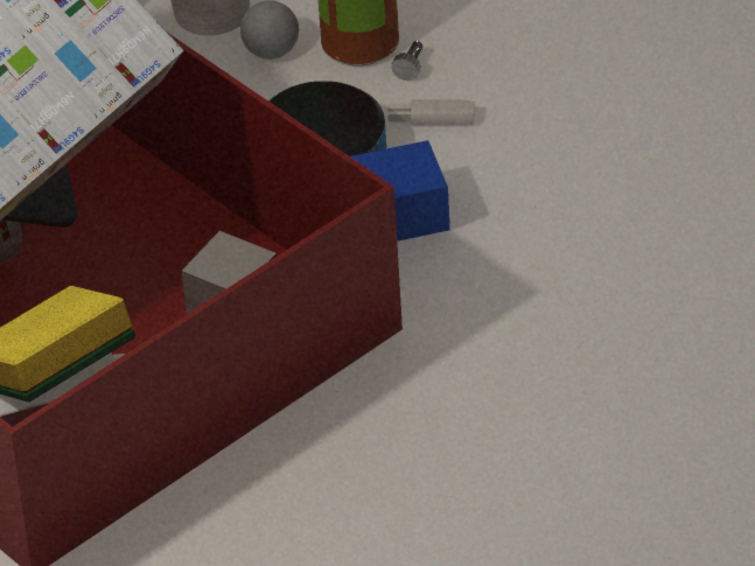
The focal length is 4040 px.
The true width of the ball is 0.04 m.
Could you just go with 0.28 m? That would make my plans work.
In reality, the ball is 0.04 m wide.
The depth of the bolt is 2.71 m.
